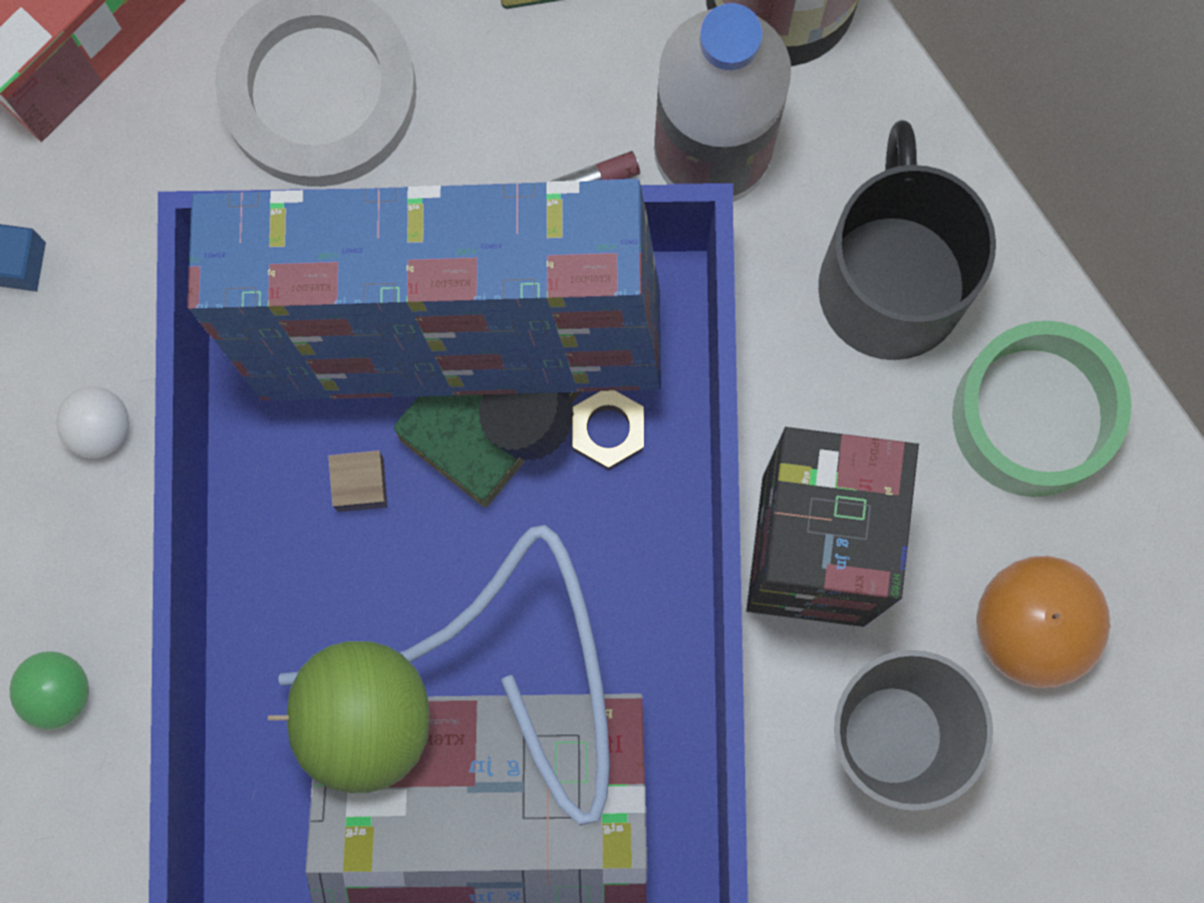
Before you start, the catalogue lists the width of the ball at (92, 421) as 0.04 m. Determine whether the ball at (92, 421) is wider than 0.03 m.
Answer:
yep
